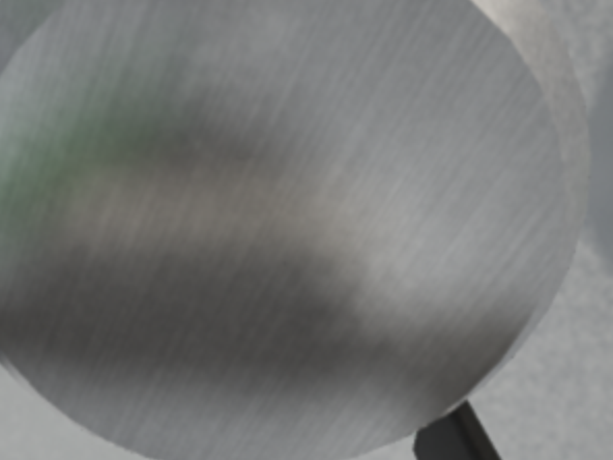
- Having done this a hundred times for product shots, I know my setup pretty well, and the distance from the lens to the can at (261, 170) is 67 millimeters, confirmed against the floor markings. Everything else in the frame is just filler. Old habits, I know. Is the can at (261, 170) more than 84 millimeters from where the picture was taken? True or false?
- false
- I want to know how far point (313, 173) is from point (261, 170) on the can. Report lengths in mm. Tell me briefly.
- 5 millimeters
